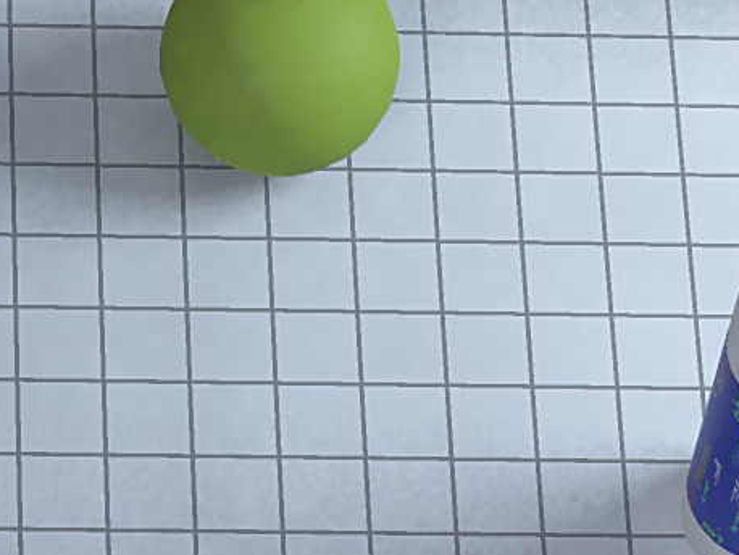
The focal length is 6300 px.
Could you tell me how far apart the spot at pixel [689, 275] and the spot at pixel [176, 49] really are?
About 0.6 feet apart.
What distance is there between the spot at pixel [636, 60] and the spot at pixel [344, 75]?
roughly 0.4 feet
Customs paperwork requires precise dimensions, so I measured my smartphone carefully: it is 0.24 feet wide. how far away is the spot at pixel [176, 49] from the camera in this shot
Its depth is about 6.5 feet.
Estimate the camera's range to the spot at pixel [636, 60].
It's roughly 6.7 feet from the lens.
